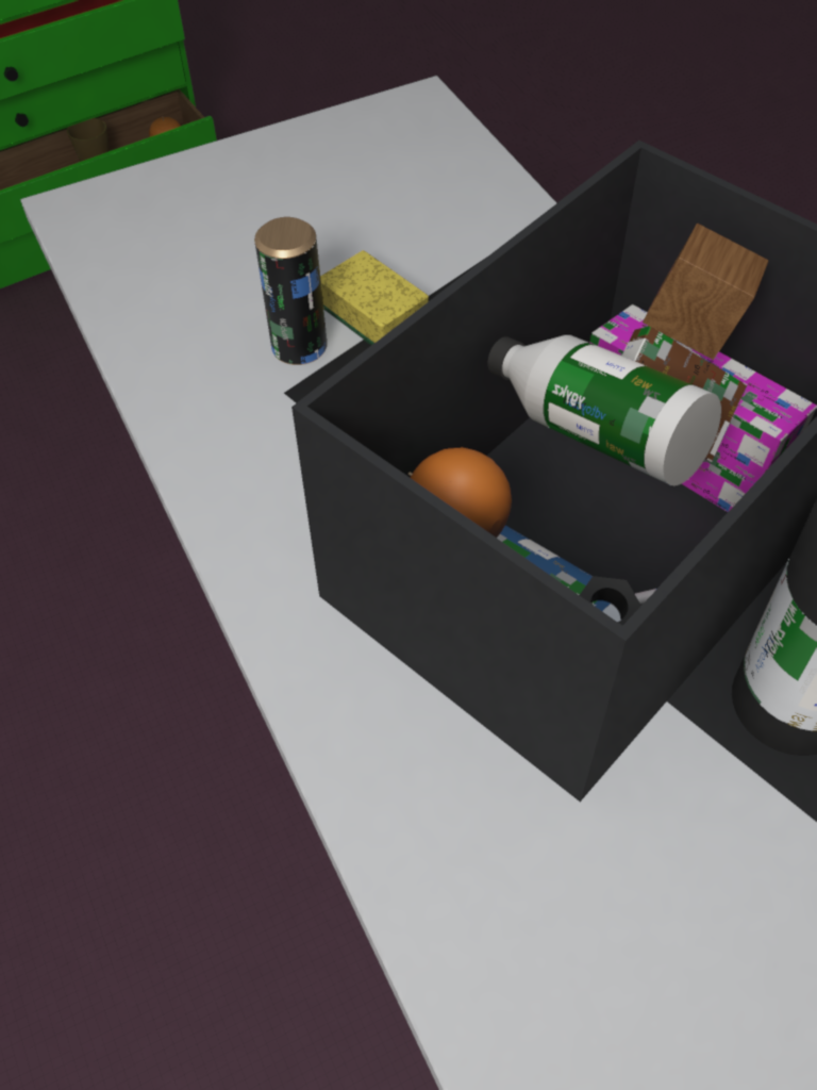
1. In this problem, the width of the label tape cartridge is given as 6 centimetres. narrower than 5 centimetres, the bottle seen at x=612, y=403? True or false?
False
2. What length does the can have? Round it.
14 centimetres
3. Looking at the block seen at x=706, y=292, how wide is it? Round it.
6 centimetres
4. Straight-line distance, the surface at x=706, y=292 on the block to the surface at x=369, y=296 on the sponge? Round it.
35 centimetres
